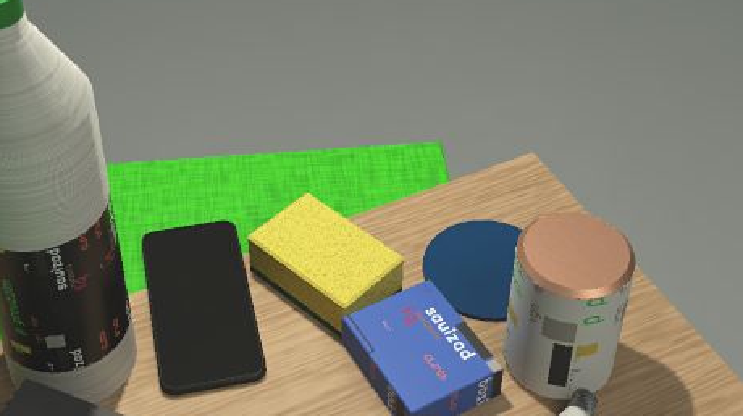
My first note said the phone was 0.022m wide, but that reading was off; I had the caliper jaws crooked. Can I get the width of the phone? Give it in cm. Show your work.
Distance: about 85.7 cm
Endpoints: (150, 315), (250, 299)
Apparent size = sqrt((250 - 150)^2 + (315 - 299)^2) = 101 px
Focal length: about 1200 px
Real size = distance * apparent size / focal length = 85.7 * 101 / 1200 = 7.2 cm
